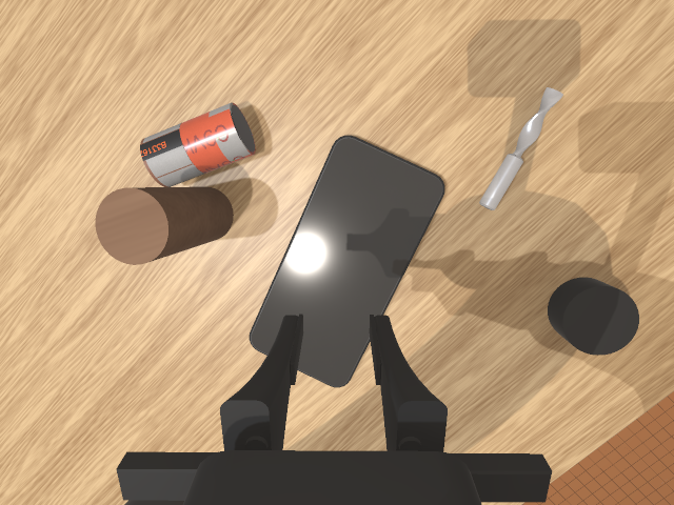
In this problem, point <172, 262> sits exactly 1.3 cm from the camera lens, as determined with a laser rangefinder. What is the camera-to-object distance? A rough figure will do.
Roughly 30 cm. The 1.3 cm figure must have the wrong number or unit.

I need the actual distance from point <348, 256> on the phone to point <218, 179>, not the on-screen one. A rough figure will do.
approx. 10 cm

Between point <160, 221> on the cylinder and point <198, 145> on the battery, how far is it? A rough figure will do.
approx. 7 cm

